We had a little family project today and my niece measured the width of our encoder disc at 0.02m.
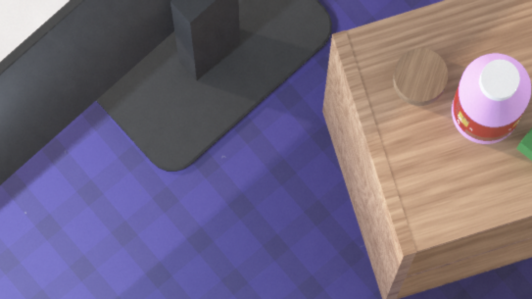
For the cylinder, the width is 0.04m.
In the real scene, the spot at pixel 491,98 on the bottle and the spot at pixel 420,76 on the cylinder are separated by 0.12m, point to point.
